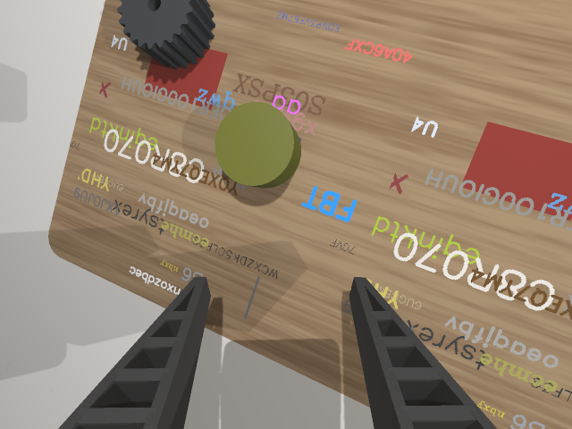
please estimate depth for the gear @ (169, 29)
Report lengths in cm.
About 13.5 cm.
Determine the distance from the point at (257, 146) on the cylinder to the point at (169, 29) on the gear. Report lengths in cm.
About 7.5 cm.
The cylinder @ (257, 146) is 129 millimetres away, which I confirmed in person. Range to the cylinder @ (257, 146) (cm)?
12.9 cm.
